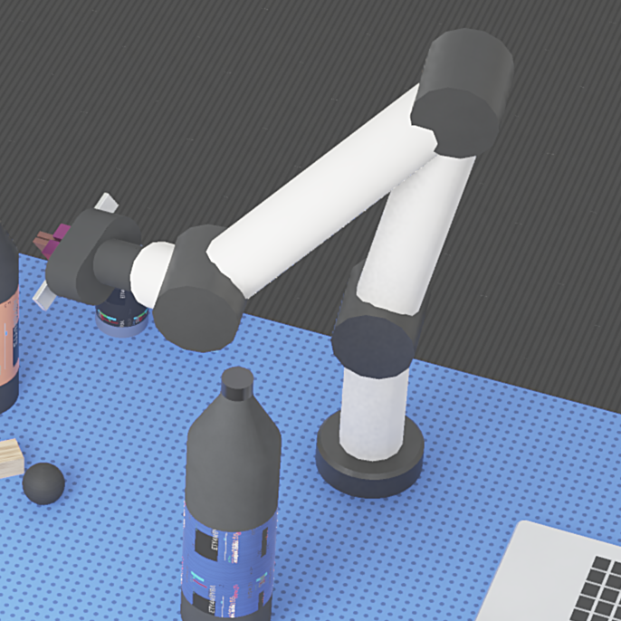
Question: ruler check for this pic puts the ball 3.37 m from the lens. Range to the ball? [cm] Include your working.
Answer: Distance = 337.0 cm (from the question)
Answer: 337.0 cm
